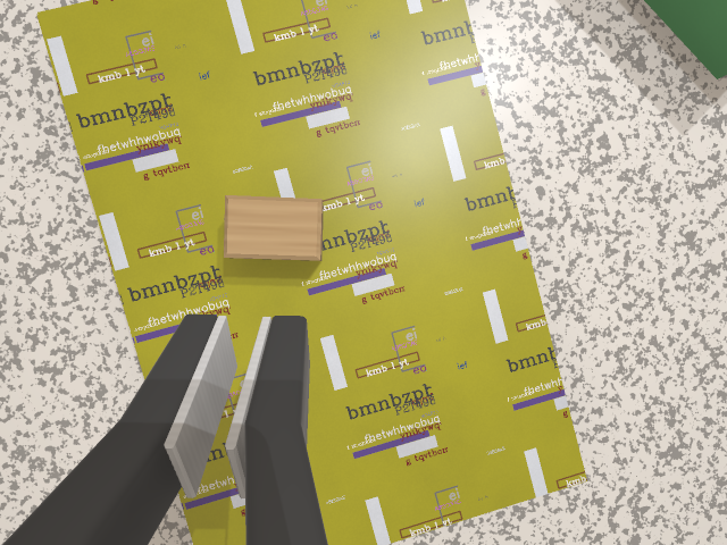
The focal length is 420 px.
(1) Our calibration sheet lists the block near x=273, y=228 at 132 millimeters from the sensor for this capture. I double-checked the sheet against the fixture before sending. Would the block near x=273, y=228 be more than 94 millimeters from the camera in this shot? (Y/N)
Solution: Y.
